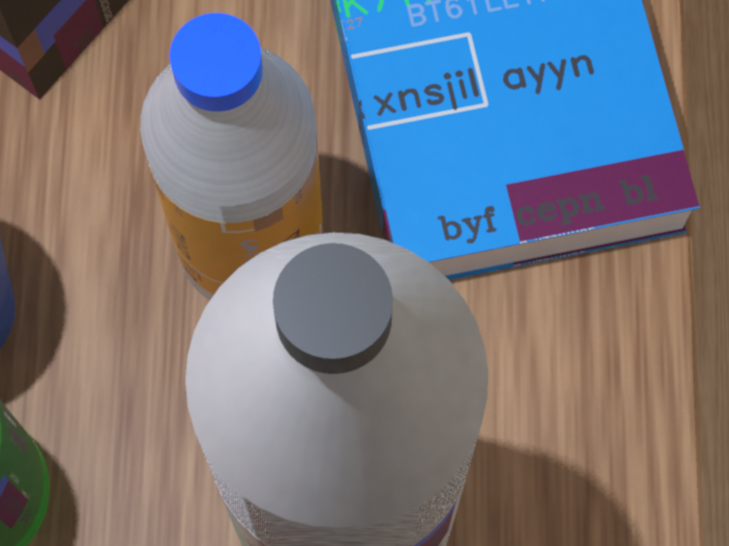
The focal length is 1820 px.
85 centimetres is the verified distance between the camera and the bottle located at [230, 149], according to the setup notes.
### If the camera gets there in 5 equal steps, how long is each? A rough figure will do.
17 centimetres.

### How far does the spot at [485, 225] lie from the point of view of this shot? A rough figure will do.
Around 102 centimetres.

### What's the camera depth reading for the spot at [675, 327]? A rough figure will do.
Around 105 centimetres.

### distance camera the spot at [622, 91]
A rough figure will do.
Around 105 centimetres.

